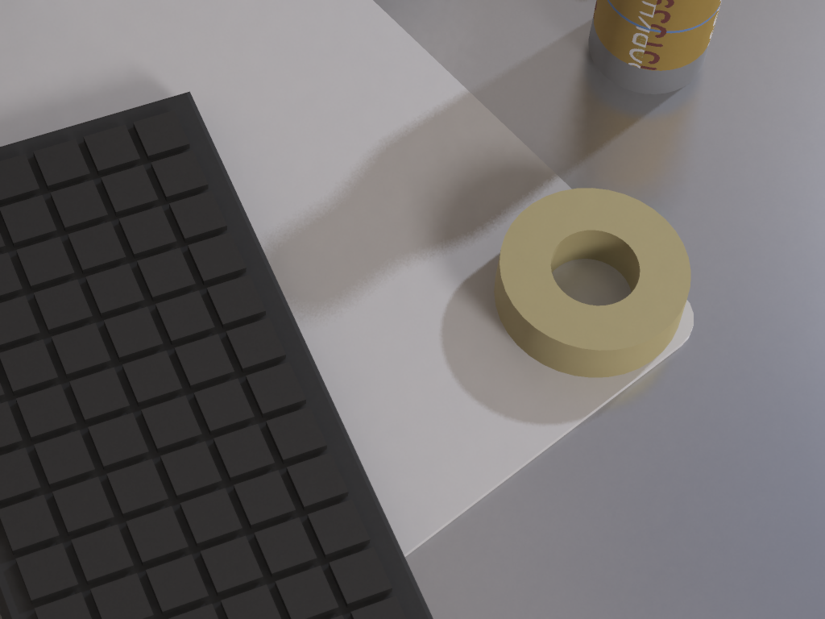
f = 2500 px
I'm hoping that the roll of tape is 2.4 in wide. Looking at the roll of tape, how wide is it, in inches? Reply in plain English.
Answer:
Probably around 2.6 in.
